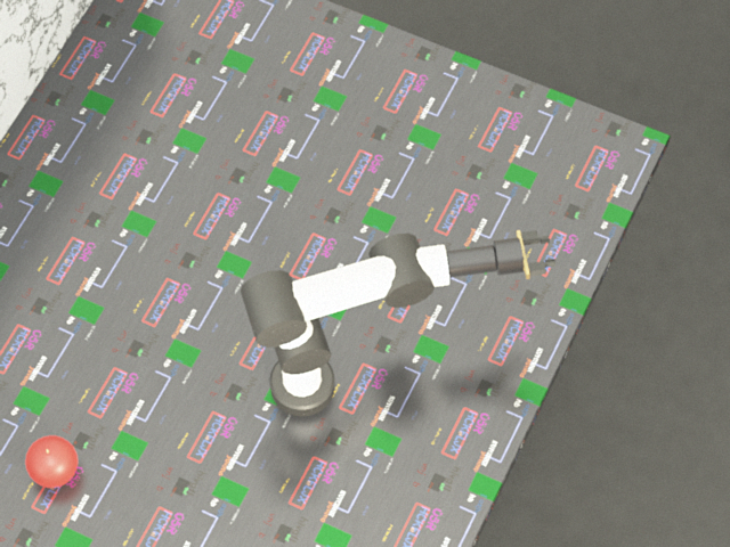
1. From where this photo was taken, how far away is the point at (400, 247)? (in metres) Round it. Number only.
3.2
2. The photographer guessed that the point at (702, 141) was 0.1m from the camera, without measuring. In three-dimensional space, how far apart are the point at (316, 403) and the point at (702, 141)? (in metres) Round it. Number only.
1.3
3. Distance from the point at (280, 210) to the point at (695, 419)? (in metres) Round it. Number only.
1
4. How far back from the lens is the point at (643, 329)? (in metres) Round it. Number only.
4.1
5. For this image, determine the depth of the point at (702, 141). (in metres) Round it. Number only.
4.3
